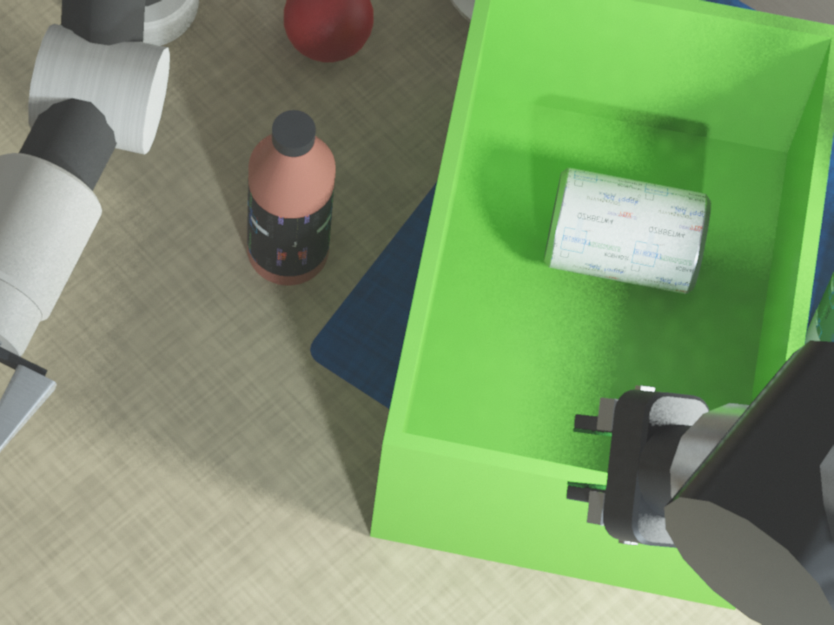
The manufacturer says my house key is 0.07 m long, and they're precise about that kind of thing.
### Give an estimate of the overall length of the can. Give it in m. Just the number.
0.11

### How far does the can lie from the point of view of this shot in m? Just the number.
1.98

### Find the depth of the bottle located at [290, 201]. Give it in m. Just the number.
1.92

